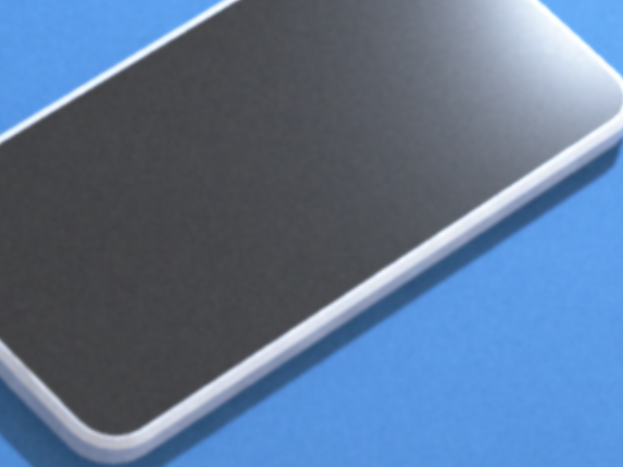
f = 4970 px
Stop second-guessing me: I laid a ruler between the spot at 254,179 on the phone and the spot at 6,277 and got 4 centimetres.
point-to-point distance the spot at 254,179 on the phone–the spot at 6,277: 4 centimetres
